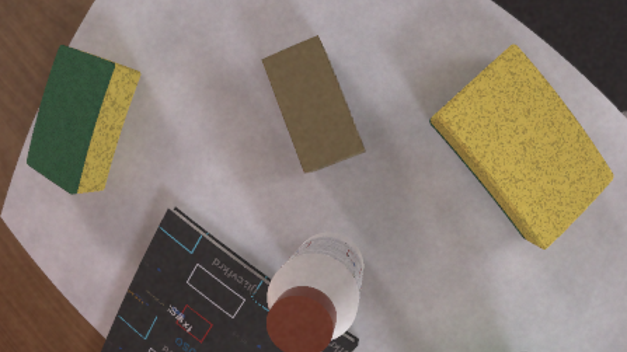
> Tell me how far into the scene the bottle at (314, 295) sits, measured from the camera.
Looks like 15.9 cm.
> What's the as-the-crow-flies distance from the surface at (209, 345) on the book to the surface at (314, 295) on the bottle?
15.1 cm or so.
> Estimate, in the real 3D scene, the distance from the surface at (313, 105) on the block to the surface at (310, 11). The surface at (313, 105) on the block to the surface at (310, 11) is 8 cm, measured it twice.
The stated value is 8 cm.
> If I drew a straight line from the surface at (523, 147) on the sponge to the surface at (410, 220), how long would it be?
Straight line: 8.7 cm.
